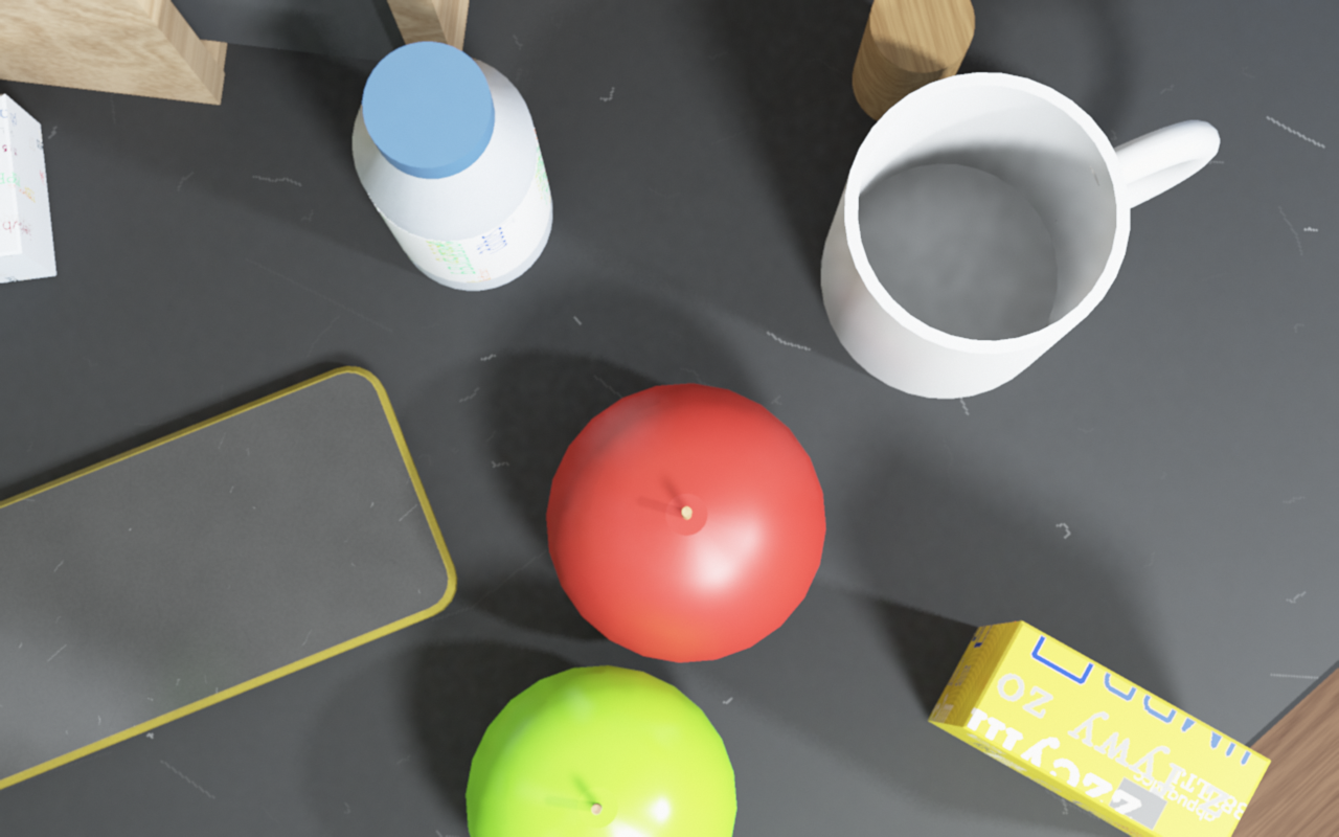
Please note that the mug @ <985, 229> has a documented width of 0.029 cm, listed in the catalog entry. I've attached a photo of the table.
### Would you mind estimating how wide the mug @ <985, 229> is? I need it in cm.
Roughly 7 cm. The 0.029 cm figure must have the wrong number or unit.

